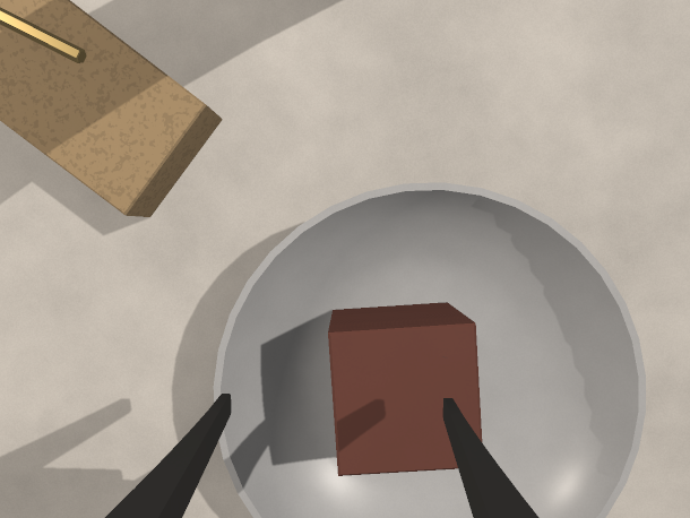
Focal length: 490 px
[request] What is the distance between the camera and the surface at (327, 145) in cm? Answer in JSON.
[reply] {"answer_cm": 23.2}
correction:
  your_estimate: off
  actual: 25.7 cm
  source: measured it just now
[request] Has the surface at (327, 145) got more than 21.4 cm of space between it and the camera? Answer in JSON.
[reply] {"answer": true}
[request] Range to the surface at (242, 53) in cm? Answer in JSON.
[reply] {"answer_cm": 25.5}
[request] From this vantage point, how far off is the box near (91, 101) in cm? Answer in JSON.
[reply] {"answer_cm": 22.6}
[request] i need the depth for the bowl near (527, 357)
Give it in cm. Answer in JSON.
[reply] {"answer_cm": 25.6}
